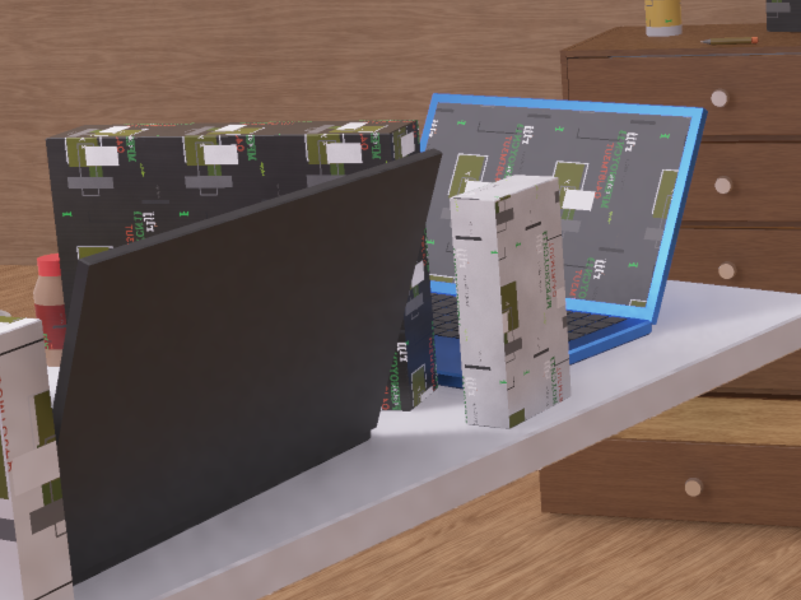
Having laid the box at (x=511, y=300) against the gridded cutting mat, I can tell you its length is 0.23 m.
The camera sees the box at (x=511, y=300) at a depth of 2 m.
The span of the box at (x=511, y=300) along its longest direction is 0.23 m.
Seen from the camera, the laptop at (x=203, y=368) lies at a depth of 1.71 m.
